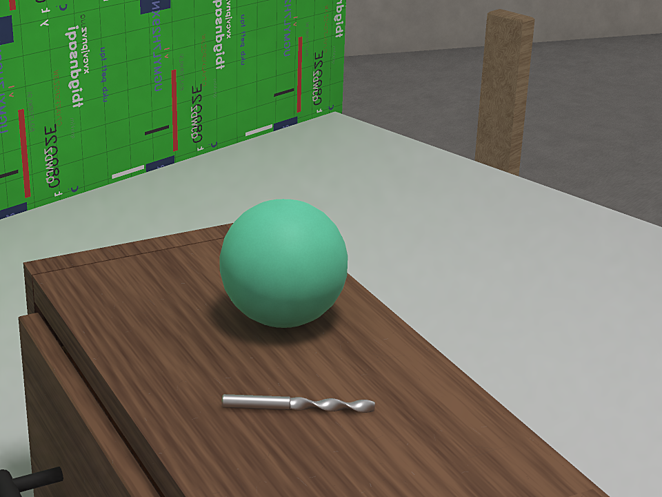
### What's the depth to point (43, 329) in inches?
27 in

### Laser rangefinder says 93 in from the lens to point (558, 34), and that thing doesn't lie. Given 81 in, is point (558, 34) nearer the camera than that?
no

